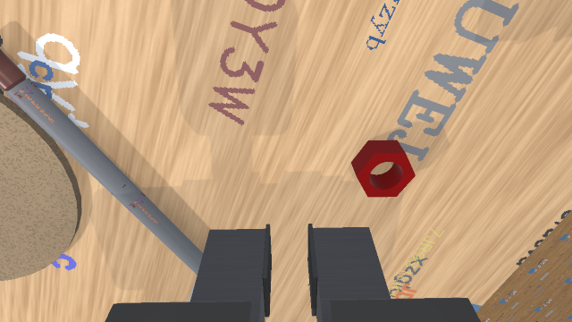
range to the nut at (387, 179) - 144mm.
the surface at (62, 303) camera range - 178mm.
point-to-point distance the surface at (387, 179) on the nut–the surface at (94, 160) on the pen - 108mm.
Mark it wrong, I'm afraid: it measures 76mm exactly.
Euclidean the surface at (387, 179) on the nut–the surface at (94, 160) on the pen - 76mm.
